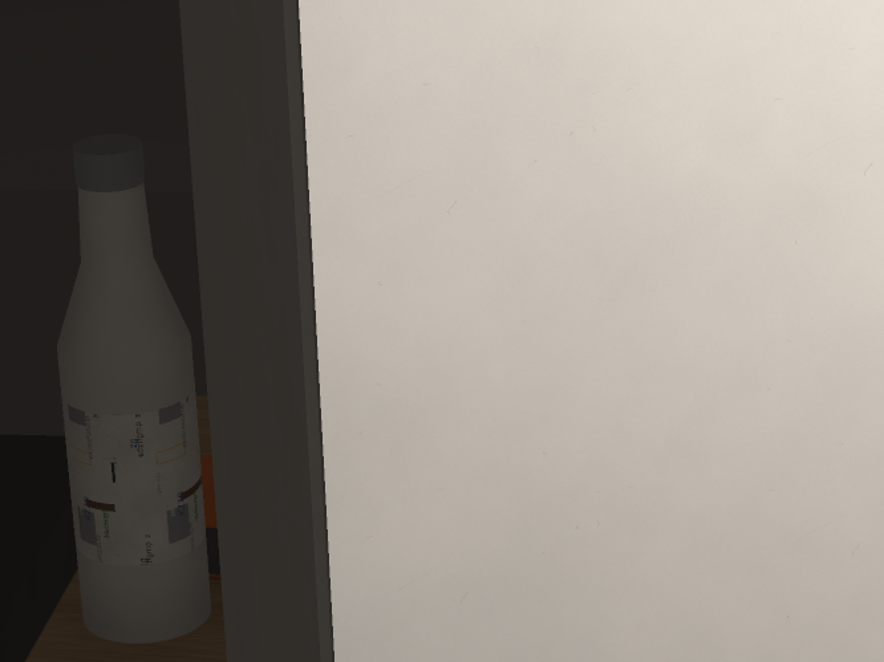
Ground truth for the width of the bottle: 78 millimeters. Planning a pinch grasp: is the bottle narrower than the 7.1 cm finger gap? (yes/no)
No
